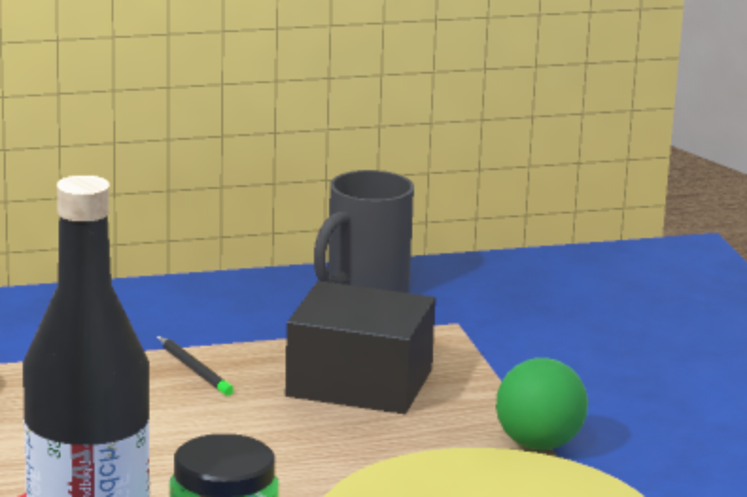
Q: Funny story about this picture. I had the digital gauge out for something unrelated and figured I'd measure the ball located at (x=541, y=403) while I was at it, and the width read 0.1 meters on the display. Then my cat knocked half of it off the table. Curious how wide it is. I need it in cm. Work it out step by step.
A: Physical span = 10.0 cm (as stated)
Answer: 10.0 cm
